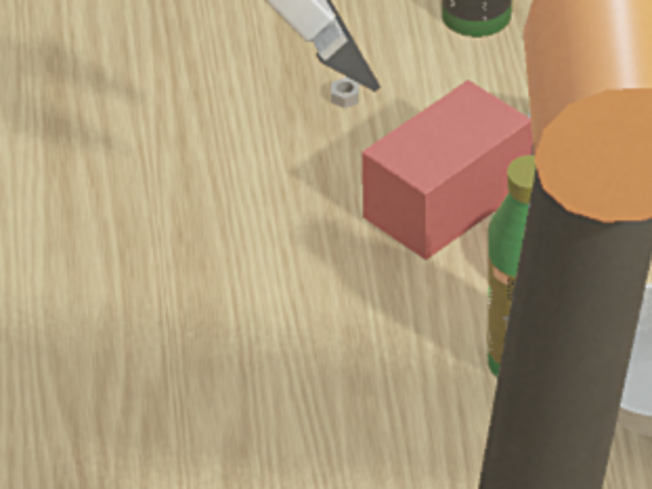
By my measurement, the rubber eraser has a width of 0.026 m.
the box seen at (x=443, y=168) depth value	2.36 m
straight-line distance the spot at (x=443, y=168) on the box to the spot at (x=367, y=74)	0.16 m
